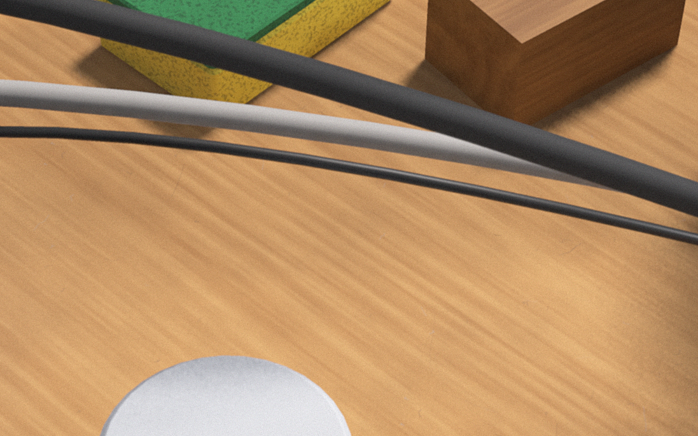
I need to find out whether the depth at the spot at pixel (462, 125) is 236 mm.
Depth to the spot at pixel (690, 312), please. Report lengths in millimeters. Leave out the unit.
661
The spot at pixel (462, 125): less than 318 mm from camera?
no
